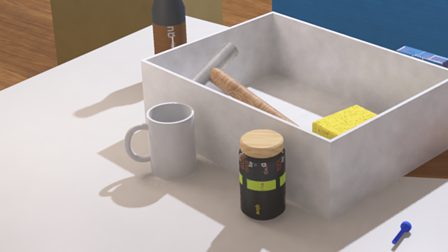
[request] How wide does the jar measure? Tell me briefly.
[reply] 0.06m, roughly.
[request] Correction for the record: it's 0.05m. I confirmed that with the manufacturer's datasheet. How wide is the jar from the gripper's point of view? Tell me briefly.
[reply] 0.05m wide.
